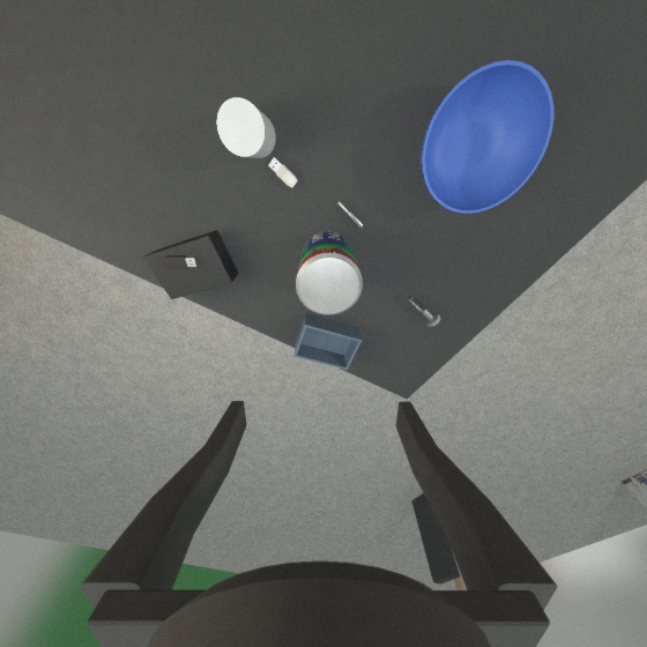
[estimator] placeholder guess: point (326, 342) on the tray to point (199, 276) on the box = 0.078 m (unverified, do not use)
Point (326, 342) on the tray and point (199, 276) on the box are 0.224 m apart.
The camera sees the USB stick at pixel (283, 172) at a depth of 0.309 m.
